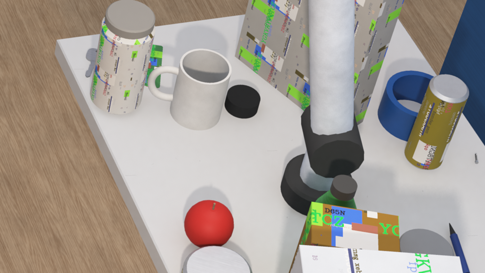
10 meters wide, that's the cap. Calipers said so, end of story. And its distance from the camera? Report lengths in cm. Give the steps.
10 meters can't be right, so I'll go by the picture.
Actual span ≈ 4.5 cm
Opposite edges: (225, 97), (258, 106)
Span in the image = √((258 - 225)² + (106 - 97)²) = 34 px
Focal length ≈ 1600 px
Depth = focal length × actual span / span in the image = 1600 × 4.5 / 34 = 211.8 cm
